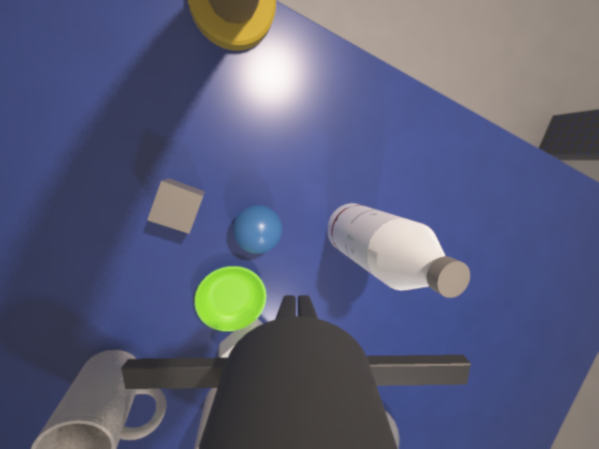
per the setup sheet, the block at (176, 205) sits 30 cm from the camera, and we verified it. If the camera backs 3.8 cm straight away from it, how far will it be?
That would be 33.8 cm.

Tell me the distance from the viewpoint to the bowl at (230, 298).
38.3 cm from the camera.

